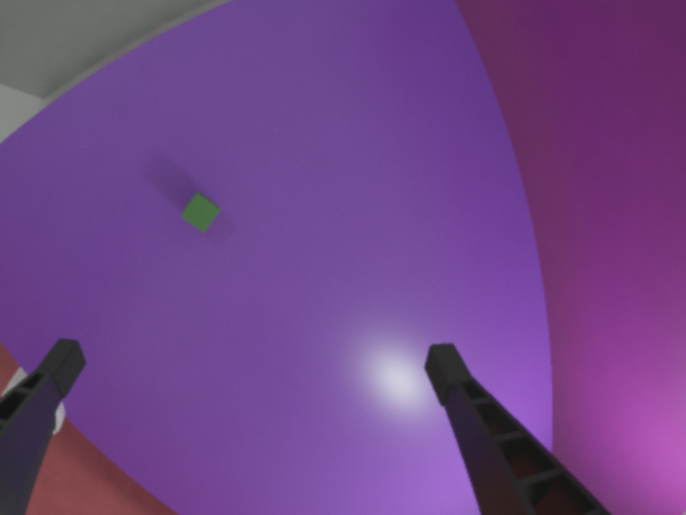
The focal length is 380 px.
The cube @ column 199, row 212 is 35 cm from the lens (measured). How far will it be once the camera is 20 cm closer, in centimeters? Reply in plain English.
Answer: It works out to 15 cm.
